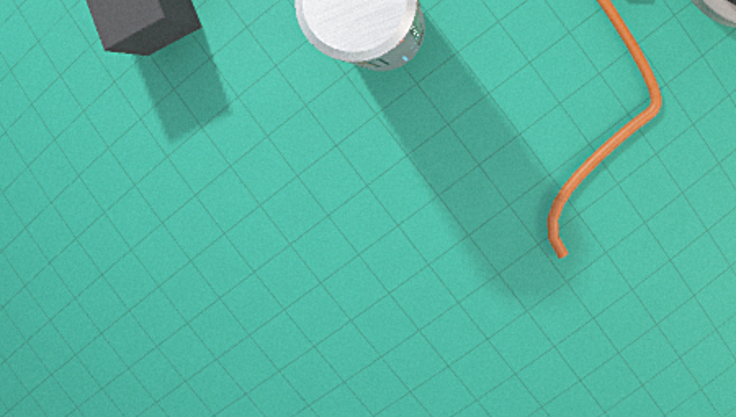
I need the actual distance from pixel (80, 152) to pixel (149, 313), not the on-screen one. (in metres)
0.12 m.
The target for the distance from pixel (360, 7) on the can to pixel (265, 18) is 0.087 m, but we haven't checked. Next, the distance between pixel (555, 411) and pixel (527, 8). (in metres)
0.266 m.
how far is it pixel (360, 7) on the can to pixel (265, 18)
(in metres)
0.155 m.
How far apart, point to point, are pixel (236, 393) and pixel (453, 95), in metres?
0.251 m.
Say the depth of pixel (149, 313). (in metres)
0.462 m.
